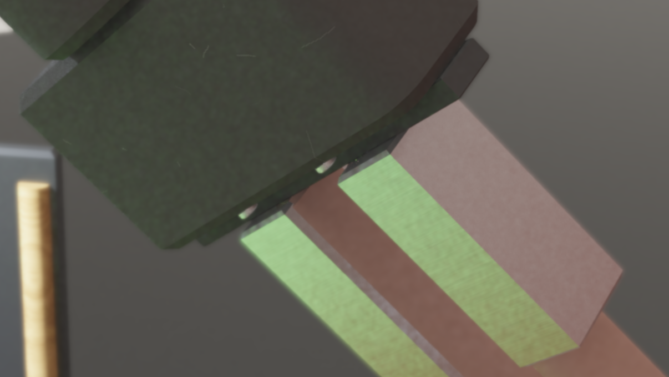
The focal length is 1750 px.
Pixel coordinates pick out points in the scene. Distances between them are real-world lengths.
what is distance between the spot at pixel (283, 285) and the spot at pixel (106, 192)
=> I'd say 2992 mm.
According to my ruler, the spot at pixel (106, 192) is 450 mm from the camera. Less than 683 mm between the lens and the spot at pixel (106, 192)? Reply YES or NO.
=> YES
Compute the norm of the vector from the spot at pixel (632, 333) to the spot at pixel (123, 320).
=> I get 1012 mm.
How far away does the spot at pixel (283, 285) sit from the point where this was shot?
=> The camera is 3668 mm from the spot at pixel (283, 285).
